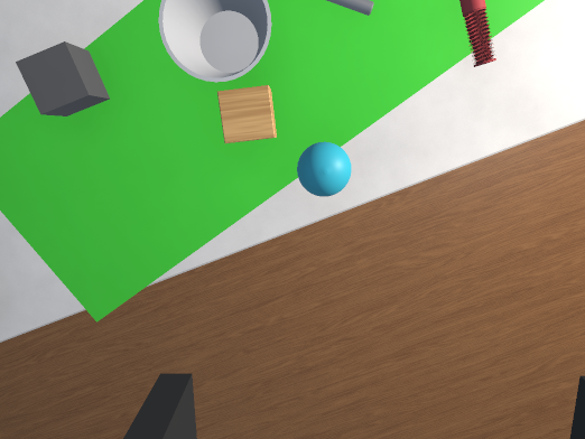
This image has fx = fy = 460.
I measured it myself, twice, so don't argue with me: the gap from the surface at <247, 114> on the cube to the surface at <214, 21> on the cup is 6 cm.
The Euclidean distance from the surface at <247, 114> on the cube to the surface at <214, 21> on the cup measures 6 cm.
